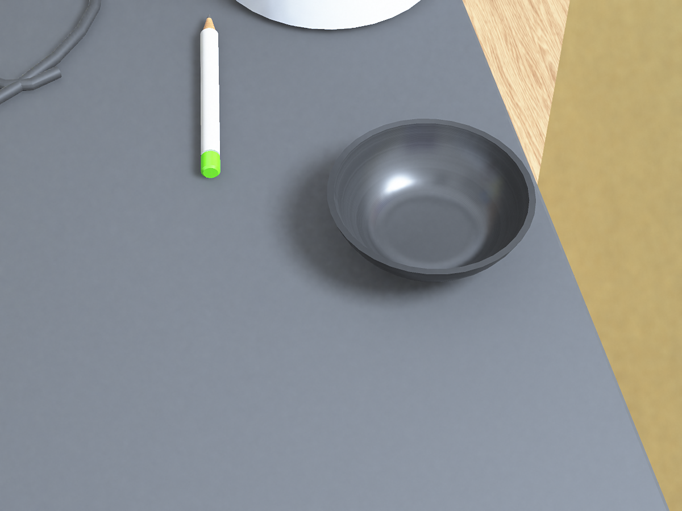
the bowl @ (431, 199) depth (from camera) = 757 mm
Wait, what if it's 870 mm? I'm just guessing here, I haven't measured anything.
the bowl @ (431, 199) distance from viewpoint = 757 mm
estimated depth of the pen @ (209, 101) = 787 mm
